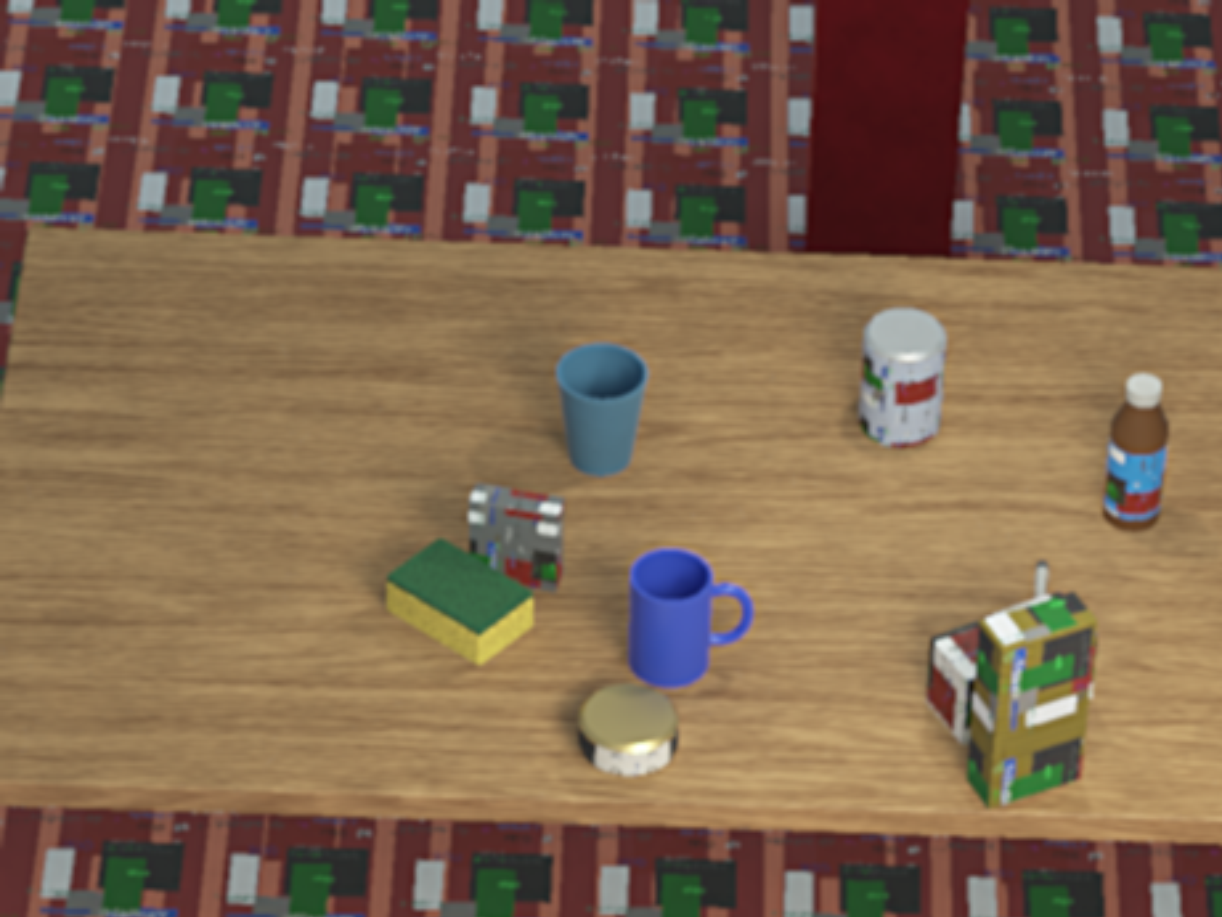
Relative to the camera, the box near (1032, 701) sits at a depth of 4.79 meters.
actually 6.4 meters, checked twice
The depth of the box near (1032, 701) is 6.4 meters.
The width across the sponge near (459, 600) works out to 0.11 meters.
